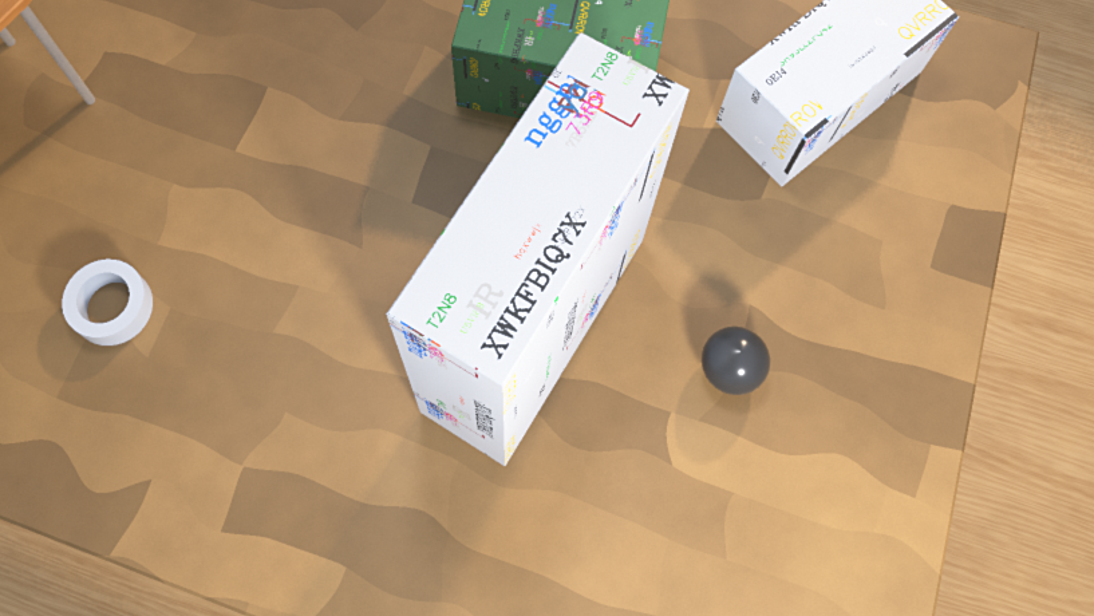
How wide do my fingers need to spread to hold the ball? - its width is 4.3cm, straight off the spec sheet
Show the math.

Actual size = 4.3 cm (your figure)
There's nothing to calculate: the width is 4.3 cm.
